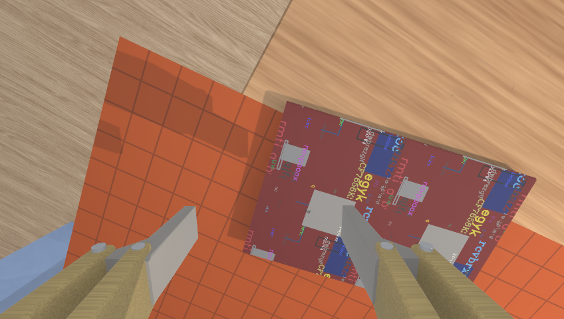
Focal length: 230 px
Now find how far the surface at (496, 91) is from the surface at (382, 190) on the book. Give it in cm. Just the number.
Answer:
11.6
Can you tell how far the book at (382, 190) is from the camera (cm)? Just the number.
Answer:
18.6
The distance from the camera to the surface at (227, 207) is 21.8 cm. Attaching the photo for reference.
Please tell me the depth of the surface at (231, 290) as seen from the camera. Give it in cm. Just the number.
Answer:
24.1
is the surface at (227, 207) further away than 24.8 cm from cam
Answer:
no
